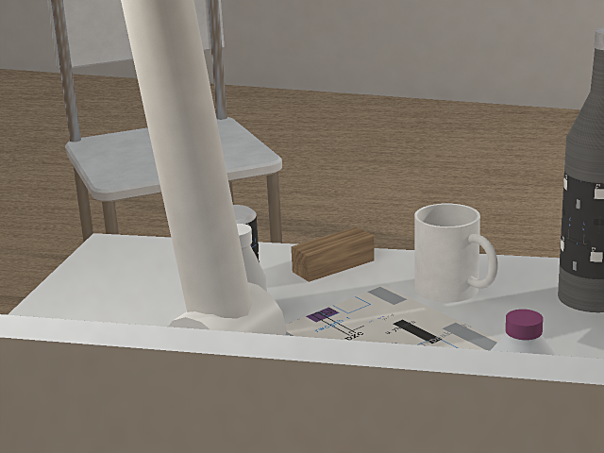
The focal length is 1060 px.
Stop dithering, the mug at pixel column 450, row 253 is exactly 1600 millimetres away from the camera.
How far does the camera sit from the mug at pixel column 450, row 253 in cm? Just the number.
160
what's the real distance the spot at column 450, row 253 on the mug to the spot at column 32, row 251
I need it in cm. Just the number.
303.4
